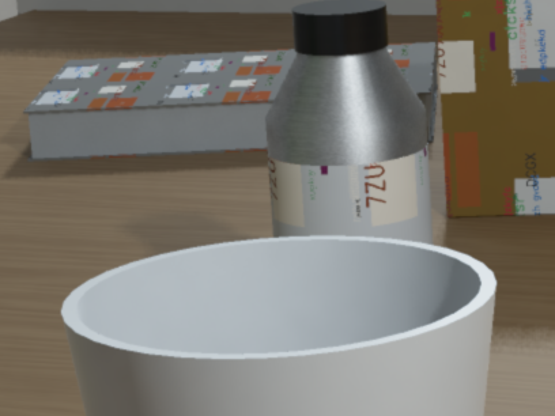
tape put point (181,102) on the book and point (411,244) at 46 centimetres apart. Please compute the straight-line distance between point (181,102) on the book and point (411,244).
46 centimetres

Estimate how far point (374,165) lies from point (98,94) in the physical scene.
31.5 centimetres

